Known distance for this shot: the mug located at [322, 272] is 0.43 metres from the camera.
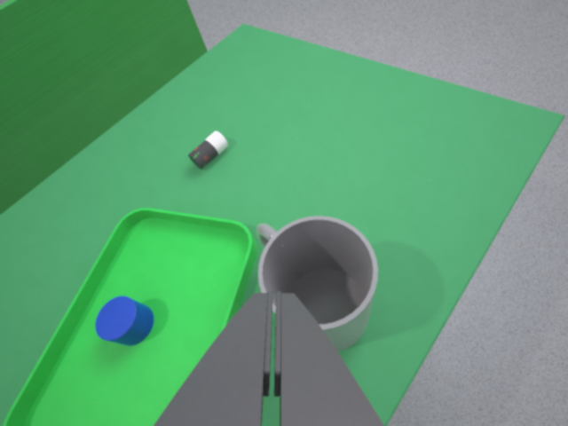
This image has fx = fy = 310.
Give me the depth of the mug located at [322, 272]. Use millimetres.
430 mm
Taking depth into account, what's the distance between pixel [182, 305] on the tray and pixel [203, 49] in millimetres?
950 mm
